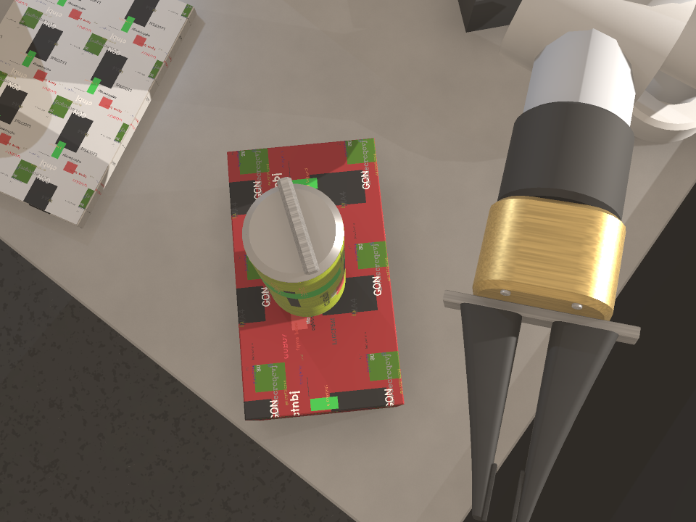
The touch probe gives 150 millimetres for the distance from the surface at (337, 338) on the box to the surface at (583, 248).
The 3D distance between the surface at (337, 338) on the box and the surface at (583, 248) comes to 150 millimetres.
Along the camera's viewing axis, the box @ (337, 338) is 378 millimetres out.
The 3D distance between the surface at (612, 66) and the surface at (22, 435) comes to 934 millimetres.
